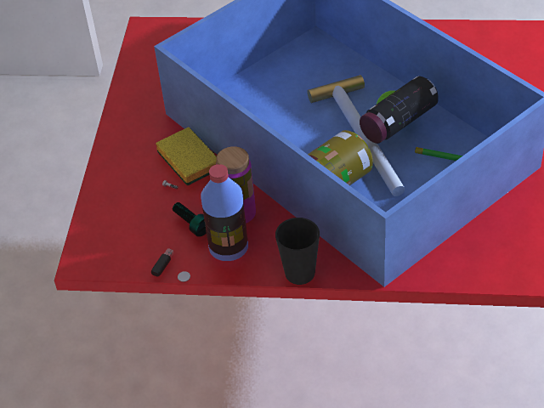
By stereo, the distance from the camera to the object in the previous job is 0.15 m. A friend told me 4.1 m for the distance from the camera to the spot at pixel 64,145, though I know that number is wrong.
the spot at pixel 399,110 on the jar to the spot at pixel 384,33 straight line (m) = 0.2
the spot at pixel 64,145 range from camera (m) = 3.2
